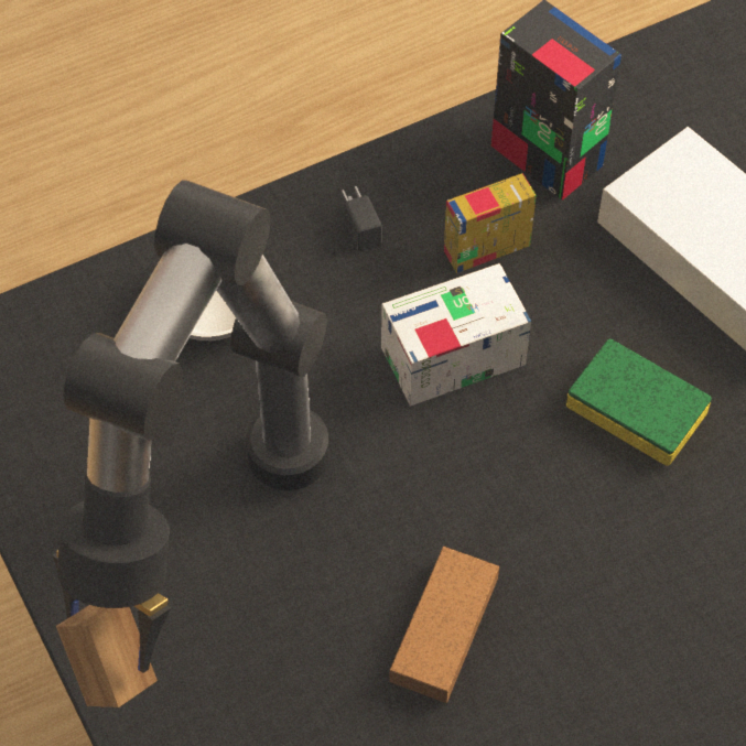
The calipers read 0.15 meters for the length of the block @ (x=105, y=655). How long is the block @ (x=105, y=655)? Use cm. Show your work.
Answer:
Physical size = 15.0 cm (from the question)
Answer: 15.0 cm
